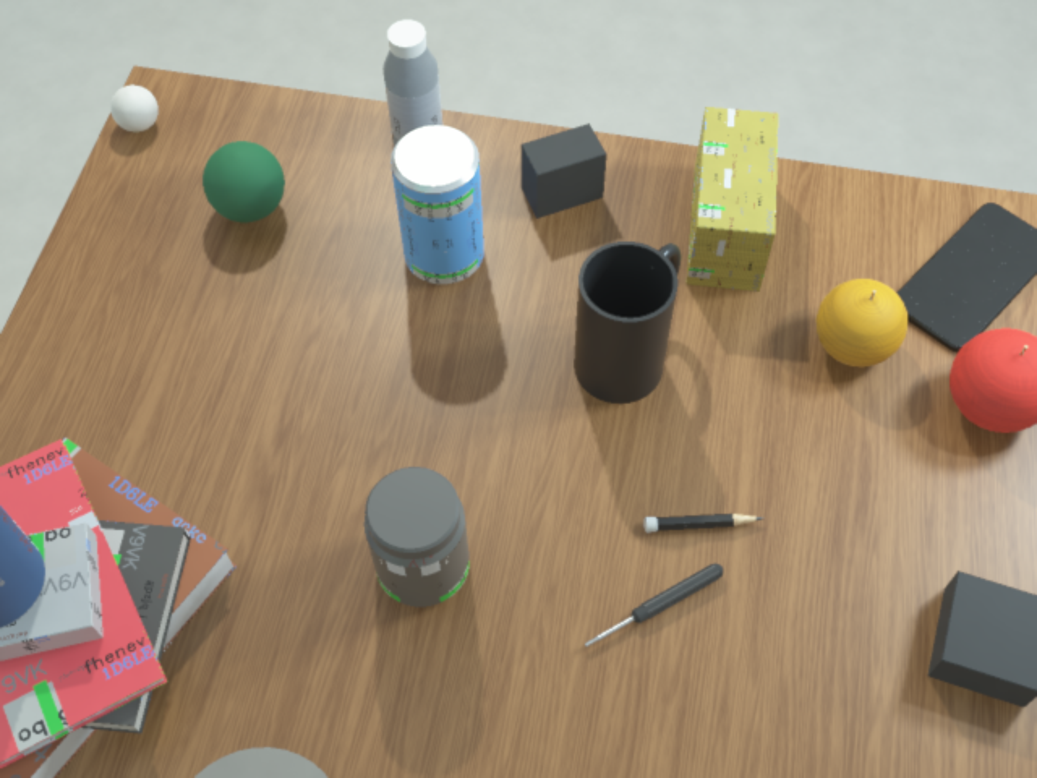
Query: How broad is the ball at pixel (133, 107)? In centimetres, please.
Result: 3.8 centimeters
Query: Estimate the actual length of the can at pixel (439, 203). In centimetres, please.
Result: 12.8 centimeters
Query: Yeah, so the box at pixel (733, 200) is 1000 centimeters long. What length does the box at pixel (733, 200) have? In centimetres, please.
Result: Roughly 14.3 centimeters. The 1000 centimeters figure must have the wrong number or unit.
